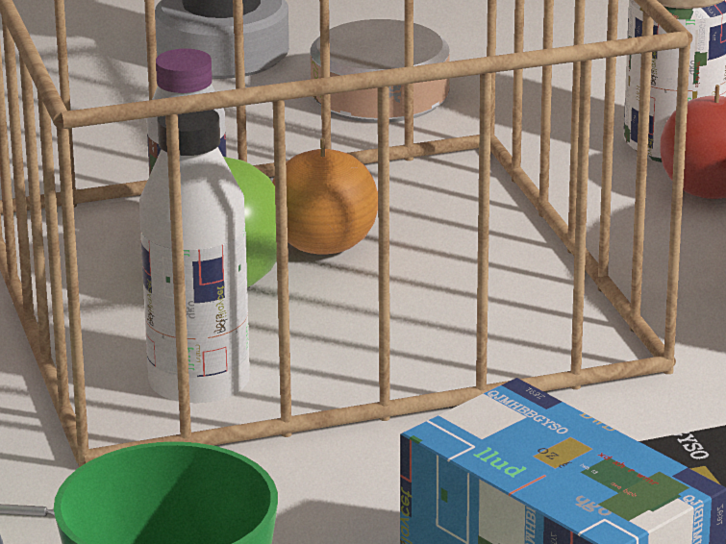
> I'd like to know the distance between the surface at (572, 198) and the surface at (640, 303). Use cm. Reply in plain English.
The vector from the surface at (572, 198) to the surface at (640, 303) has a length of 7.4 cm.
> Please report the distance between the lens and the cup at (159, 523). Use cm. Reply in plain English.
The cup at (159, 523) is at a depth of 118.1 cm.
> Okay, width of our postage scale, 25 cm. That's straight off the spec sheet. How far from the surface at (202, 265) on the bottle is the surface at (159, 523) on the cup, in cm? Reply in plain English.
As the crow flies, the surface at (159, 523) on the cup to the surface at (202, 265) on the bottle is 19.5 cm.
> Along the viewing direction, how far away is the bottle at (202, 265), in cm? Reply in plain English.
The z-distance from the camera to the bottle at (202, 265) is 134.1 cm.
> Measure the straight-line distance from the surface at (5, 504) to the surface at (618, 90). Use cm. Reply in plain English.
From the surface at (5, 504) to the surface at (618, 90) it is 57 cm.
